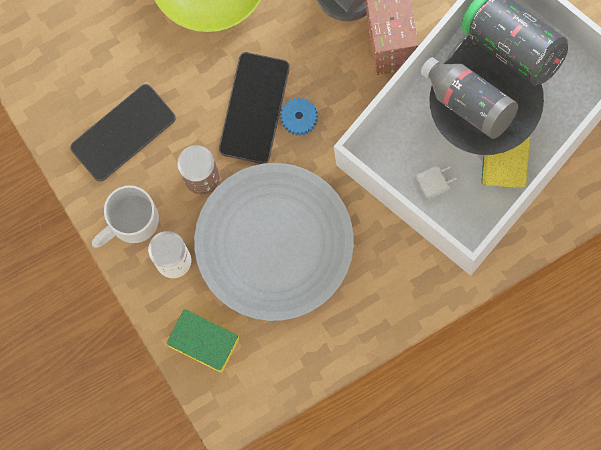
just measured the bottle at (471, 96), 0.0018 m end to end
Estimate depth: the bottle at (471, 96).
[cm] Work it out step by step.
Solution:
0.0018 m can't be right, so I'll go by the picture.
Real span: about 15.4 cm
Opposite edges: (424, 63), (509, 124)
Apparent span = sqrt((509 - 424)^2 + (124 - 63)^2) = 105 px
Focal length: about 2950 px
Depth = focal length * real span / apparent span = 2950 * 15.4 / 105 = 432.7 cm
